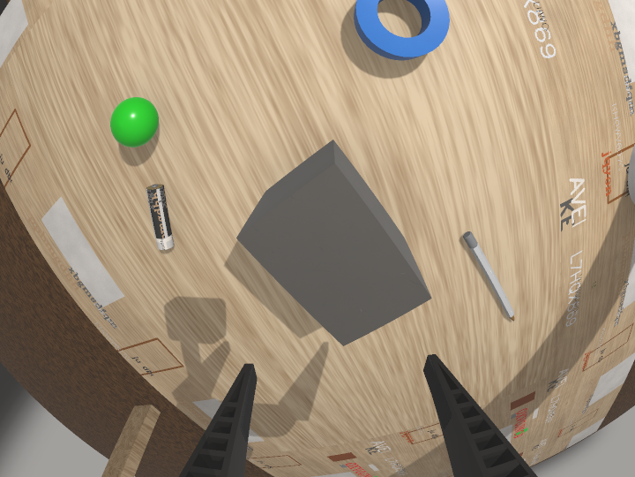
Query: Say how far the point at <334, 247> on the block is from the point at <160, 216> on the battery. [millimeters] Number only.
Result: 142
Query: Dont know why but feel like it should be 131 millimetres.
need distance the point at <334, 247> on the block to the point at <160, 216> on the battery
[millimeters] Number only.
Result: 142
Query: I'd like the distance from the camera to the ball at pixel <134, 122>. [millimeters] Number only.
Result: 158
